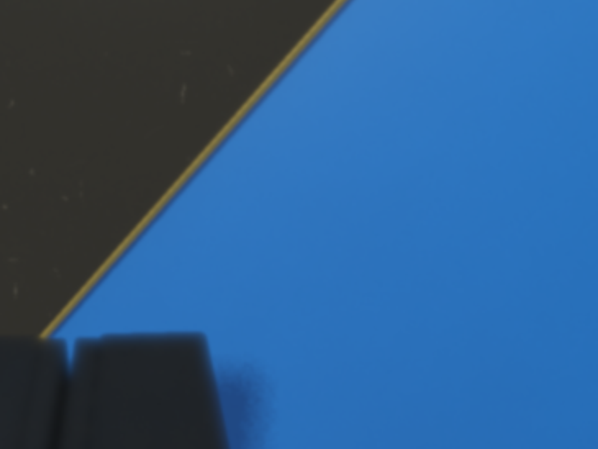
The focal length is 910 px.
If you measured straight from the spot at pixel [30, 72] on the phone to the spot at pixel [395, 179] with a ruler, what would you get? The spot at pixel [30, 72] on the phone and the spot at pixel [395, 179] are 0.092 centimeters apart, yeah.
0.092 centimeters can't be right. It looks like about 8.1 centimeters.
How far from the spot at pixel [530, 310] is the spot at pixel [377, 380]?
4.1 centimeters
